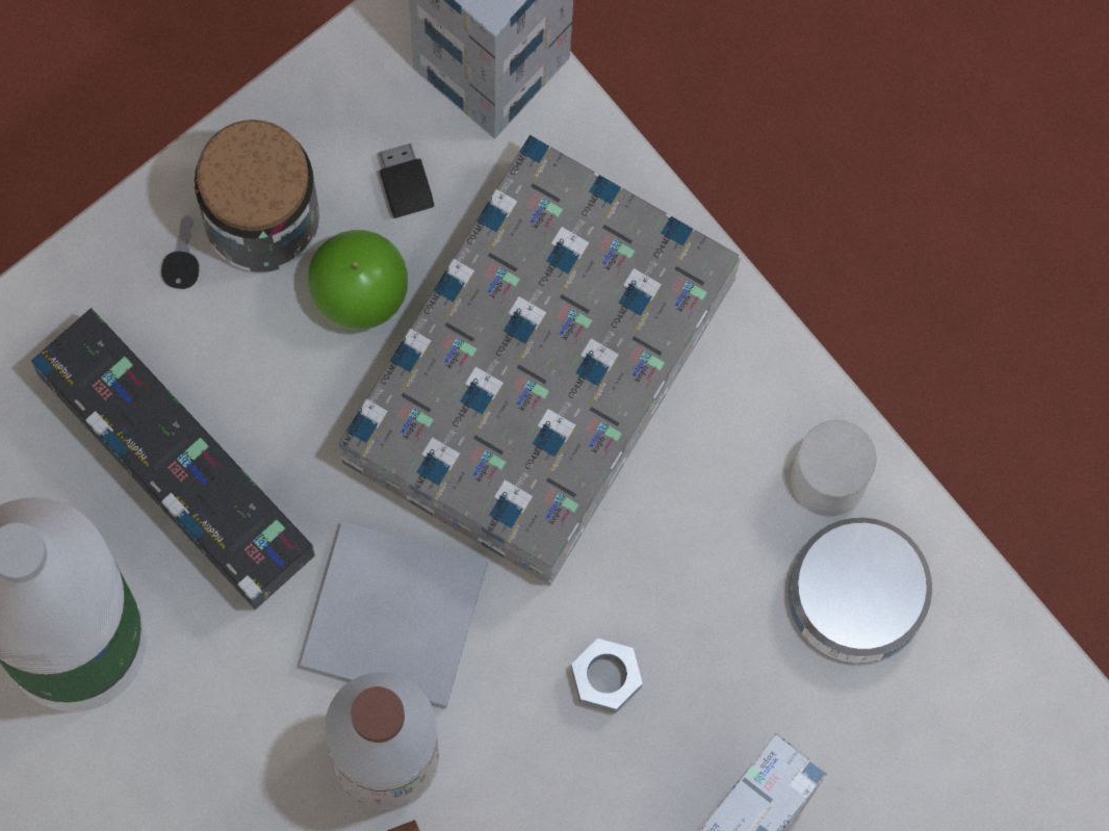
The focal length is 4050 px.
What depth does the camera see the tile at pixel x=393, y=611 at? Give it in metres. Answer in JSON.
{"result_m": 2.46}
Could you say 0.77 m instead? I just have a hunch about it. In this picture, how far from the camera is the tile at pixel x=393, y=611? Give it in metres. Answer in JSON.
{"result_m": 2.46}
